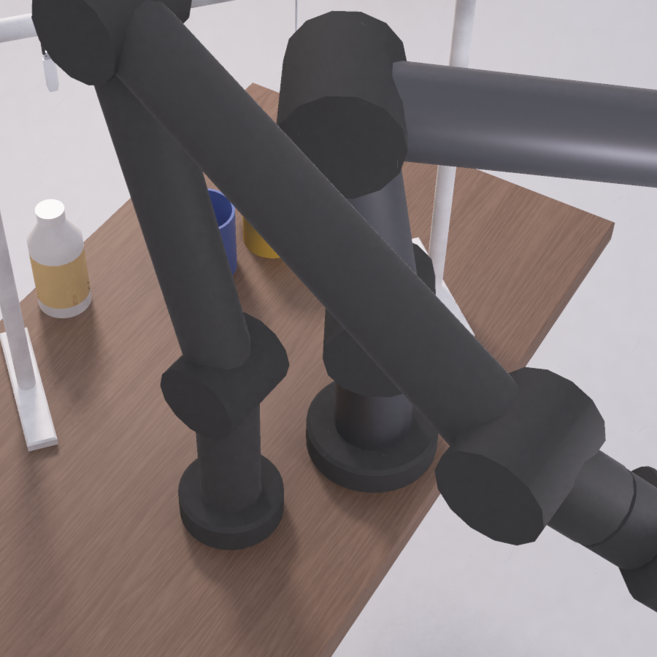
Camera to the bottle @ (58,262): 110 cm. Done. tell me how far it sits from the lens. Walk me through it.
Depth = 110.0 cm, as given
There's nothing to calculate: the depth is 110.0 cm.
